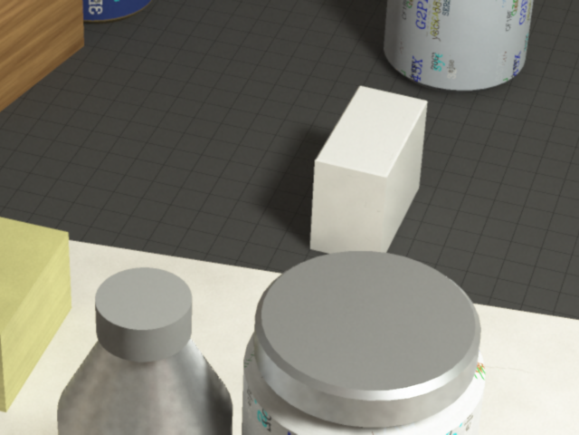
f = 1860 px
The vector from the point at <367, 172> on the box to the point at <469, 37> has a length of 6 inches.
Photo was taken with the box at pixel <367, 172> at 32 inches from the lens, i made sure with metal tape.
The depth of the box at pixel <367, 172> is 32 inches.
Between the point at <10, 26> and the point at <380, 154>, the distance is 8 inches.
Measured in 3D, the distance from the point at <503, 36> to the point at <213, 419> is 16 inches.
